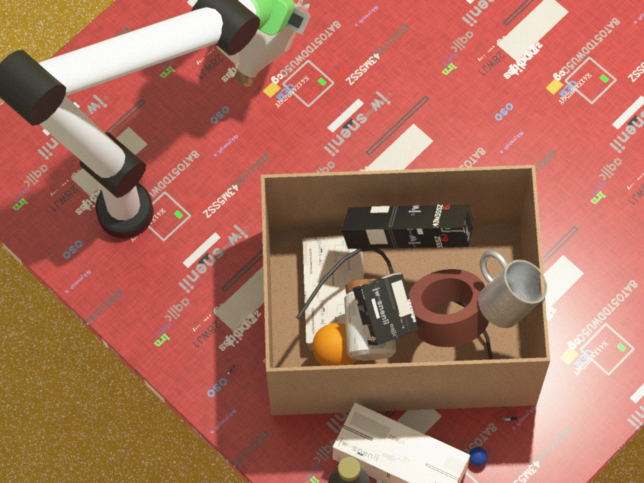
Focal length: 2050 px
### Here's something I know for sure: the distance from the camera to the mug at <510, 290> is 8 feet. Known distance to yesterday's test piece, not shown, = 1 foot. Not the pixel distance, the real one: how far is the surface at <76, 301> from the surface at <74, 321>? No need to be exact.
roughly 2 feet

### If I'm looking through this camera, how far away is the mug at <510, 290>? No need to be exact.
8 feet

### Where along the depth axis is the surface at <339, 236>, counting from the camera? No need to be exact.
roughly 9 feet

